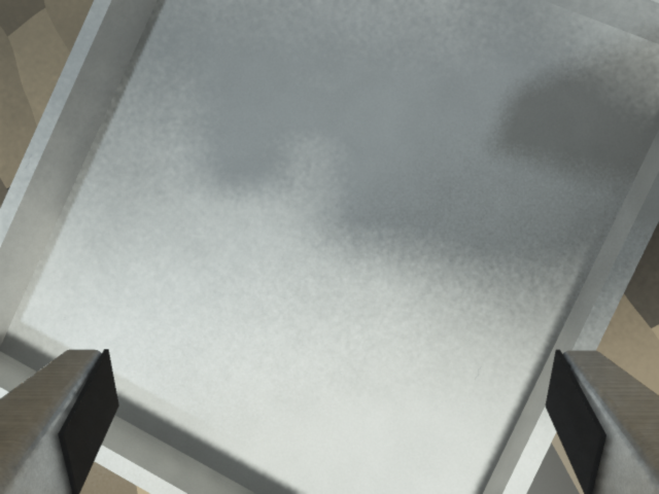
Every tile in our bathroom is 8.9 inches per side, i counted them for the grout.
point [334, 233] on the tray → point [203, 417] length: 3.3 inches.
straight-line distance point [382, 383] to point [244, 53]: 5.2 inches.
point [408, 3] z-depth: 9.1 inches.
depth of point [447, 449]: 8.8 inches.
